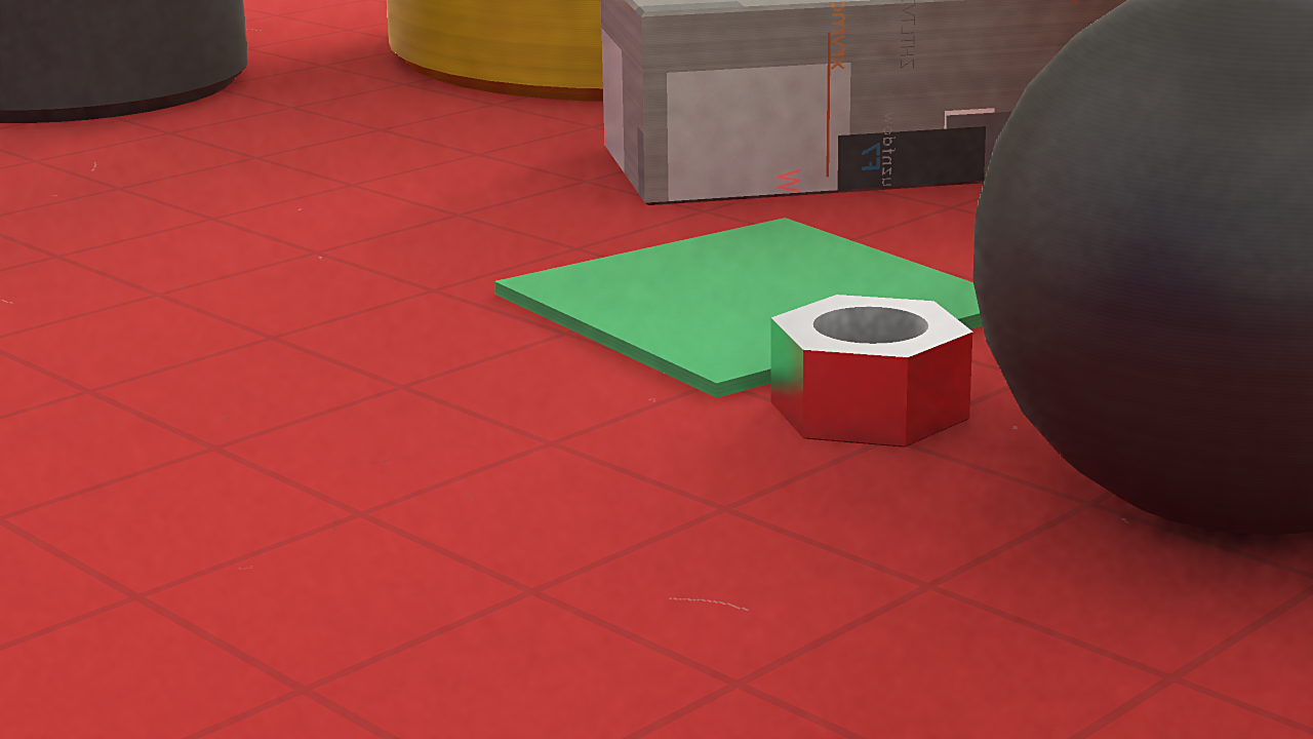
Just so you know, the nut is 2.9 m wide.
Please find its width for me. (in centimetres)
About 2.9 cm, going by the photo. Is 2.9 m a typo?

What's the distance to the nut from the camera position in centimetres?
30 cm

